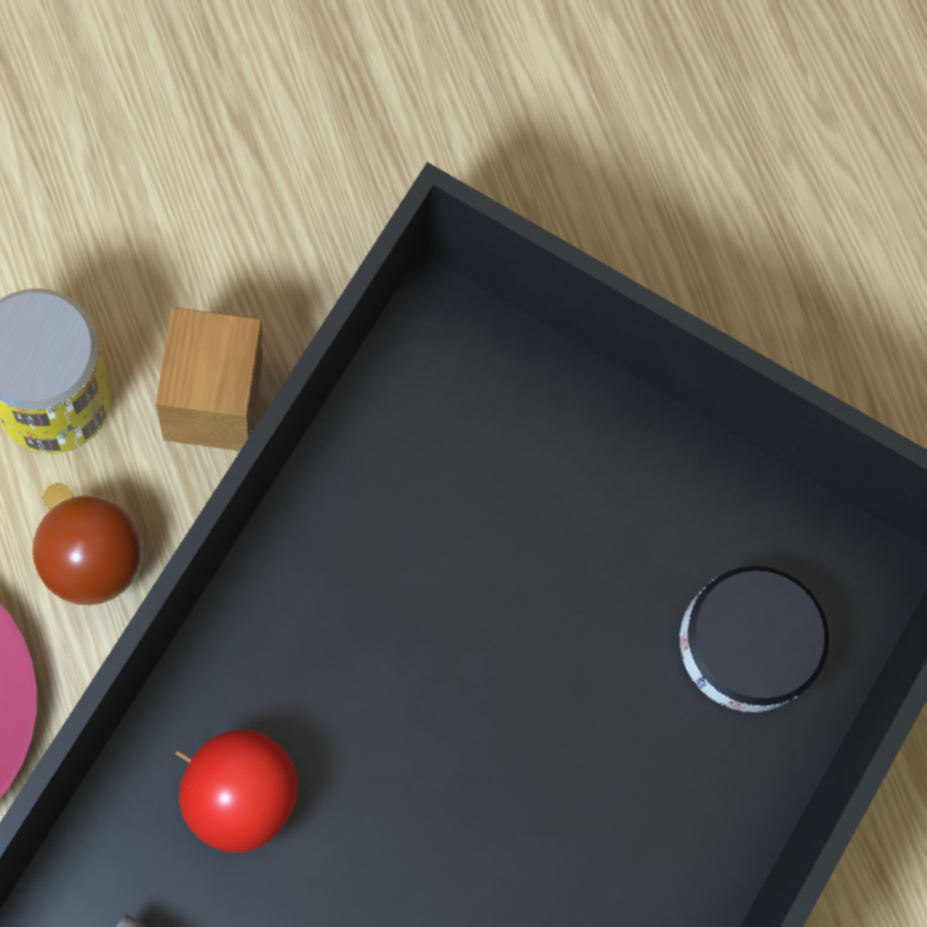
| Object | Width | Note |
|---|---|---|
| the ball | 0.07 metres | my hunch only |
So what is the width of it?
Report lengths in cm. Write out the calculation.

Distance from the camera: about 127.2 cm
Edge pixels: (32, 550), (142, 550)
Apparent span = 142 - 32 = 110 px
Focal length: about 2140 px
True span = distance from the camera * apparent span / focal length = 127.2 * 110 / 2140 = 6.5 cm
